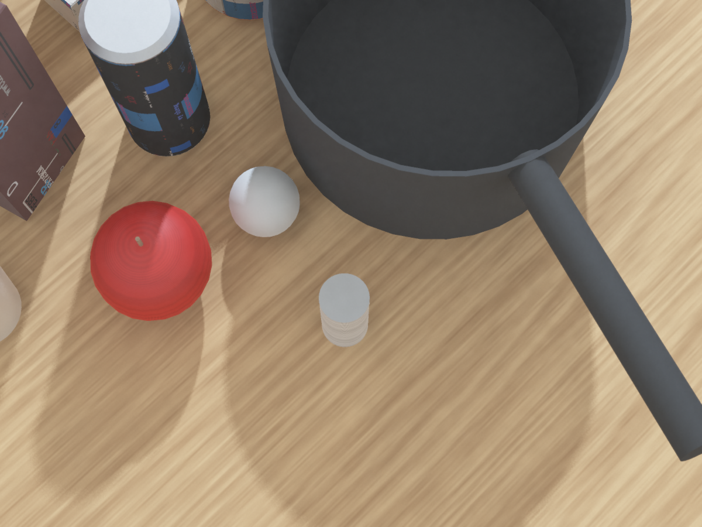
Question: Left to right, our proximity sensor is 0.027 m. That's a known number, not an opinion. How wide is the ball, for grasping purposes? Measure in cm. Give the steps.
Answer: Depth ~ 63.2 cm
Opposite edges: (239, 176), (289, 226)
Span in pixels = sqrt((289 - 239)**2 + (226 - 176)**2) = 71 px
Focal length ~ 1060 px
Physical span = depth * span in pixels / focal length = 63.2 * 71 / 1060 = 4.2 cm
